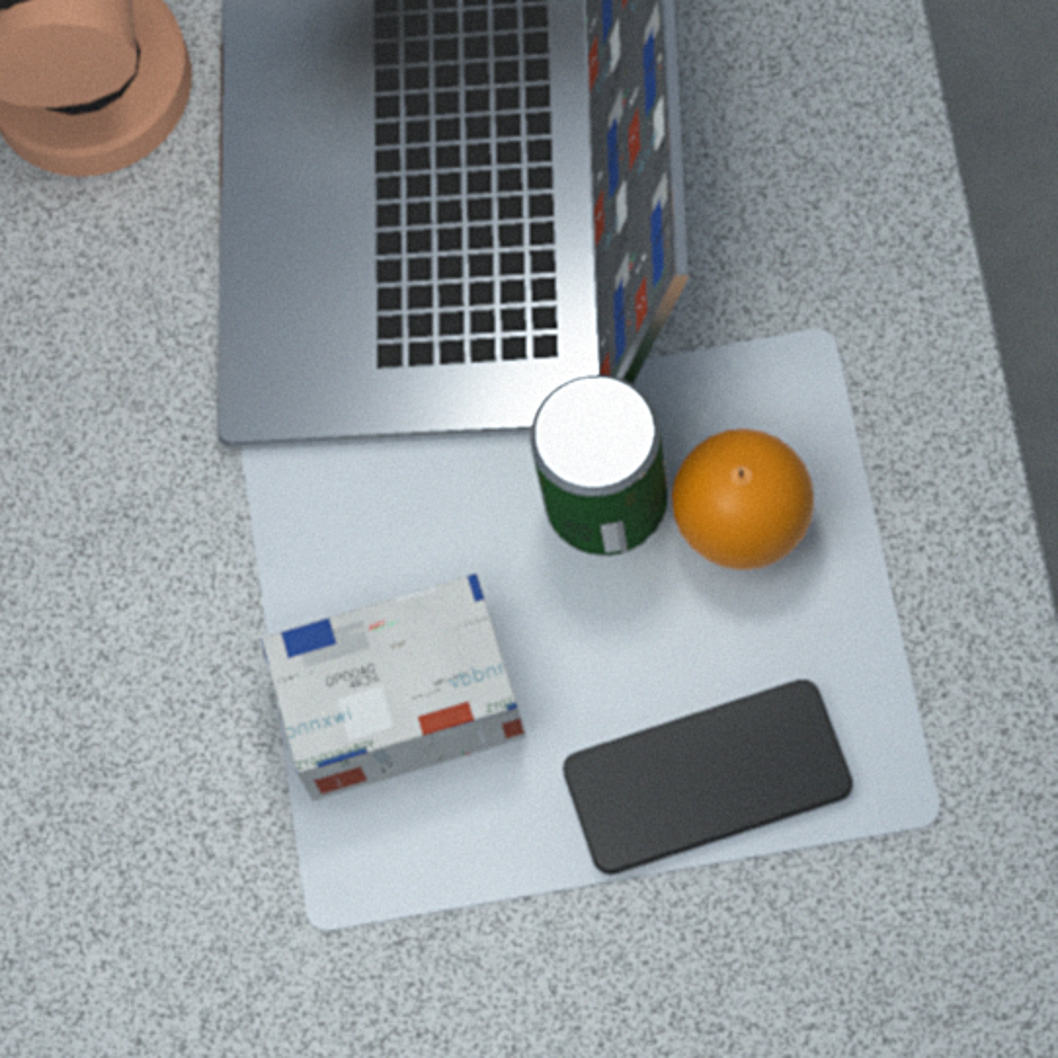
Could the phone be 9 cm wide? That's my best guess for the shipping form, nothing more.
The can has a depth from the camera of 184 cm.
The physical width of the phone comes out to 7 cm.
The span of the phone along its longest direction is 15 cm.
